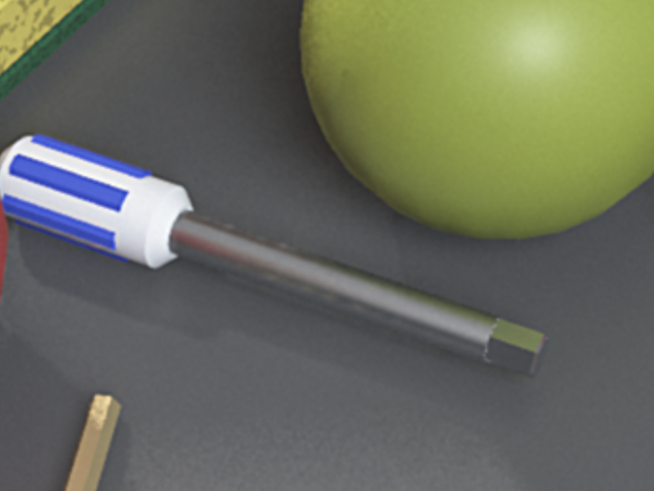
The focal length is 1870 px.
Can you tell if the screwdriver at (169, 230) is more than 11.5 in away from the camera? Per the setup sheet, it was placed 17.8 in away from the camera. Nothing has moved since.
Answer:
Yes
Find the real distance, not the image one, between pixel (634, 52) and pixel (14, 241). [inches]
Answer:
6.5 in
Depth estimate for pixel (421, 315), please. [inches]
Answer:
17 in
